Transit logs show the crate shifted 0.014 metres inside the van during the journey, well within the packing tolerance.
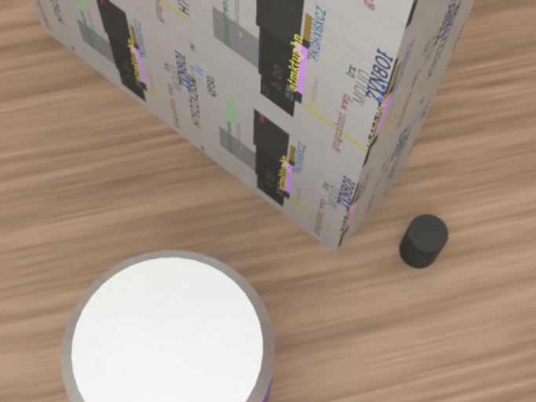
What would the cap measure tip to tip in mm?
Roughly 27 millimetres

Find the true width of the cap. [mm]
Roughly 18 millimetres

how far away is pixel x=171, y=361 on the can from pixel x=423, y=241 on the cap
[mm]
Roughly 161 millimetres

